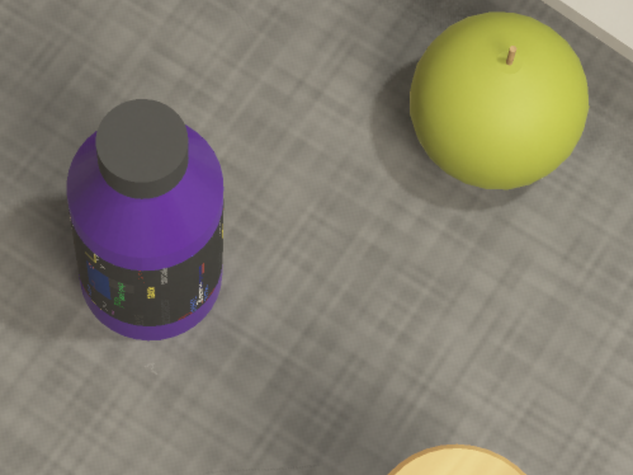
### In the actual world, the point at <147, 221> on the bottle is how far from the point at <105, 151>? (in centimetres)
Approx. 3 centimeters

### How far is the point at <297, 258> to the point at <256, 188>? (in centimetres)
Approx. 3.2 centimeters

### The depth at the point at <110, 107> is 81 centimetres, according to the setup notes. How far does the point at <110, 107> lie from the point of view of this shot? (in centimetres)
81 centimeters

